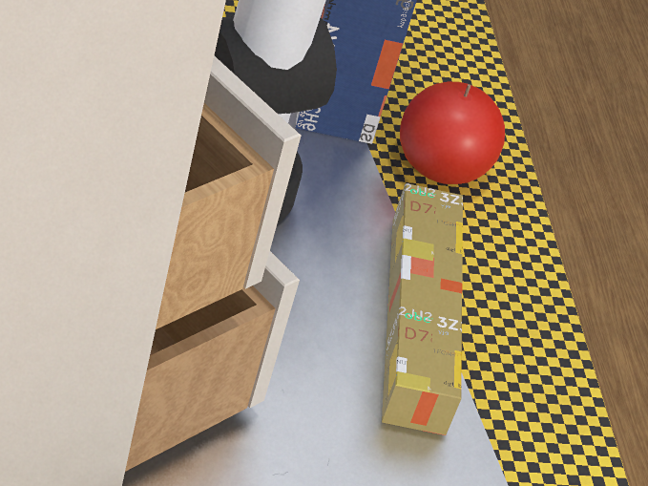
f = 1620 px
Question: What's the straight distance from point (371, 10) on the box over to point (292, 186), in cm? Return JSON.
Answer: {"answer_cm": 14.2}

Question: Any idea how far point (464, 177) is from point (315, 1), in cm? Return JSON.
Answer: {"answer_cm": 23.2}

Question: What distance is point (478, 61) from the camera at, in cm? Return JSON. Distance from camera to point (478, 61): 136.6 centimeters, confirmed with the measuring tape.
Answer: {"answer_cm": 136.6}

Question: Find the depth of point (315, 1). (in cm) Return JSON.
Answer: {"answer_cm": 103.6}

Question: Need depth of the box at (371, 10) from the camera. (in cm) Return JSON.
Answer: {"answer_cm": 117.1}

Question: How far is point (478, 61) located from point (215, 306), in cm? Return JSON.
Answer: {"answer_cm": 46.2}

